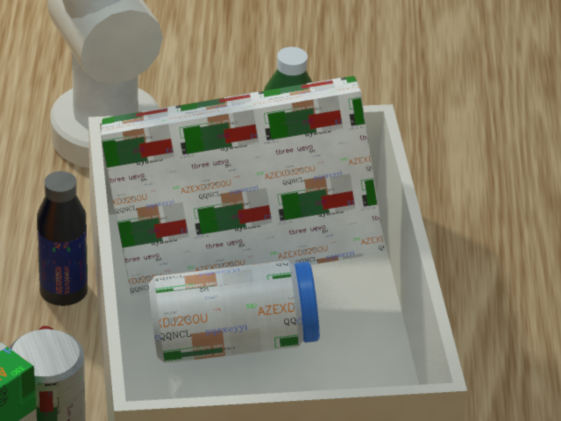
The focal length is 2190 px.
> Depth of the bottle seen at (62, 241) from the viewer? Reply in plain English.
The distance from the camera to the bottle seen at (62, 241) is 2.04 m.
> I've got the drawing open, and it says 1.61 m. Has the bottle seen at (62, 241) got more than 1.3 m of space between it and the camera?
yes
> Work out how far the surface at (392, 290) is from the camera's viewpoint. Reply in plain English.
The depth of the surface at (392, 290) is 1.68 m.
